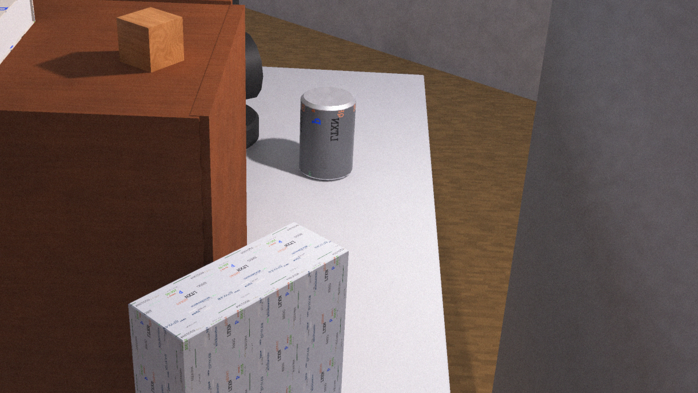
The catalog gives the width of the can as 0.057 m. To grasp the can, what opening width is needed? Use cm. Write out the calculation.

Real size: about 5.7 cm (given)
Answer: 5.7 cm
